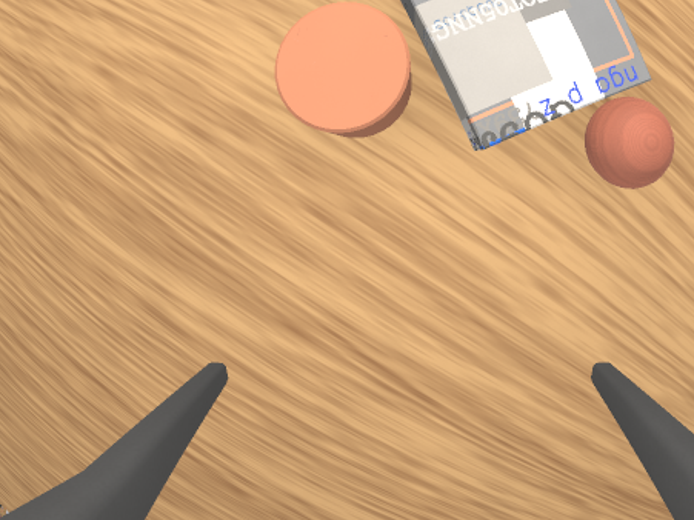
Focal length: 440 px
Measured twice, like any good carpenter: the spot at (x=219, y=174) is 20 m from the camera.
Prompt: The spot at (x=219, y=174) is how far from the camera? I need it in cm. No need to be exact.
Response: I think there's been a mix-up: it looks like 20 centimeters, not 20 m.

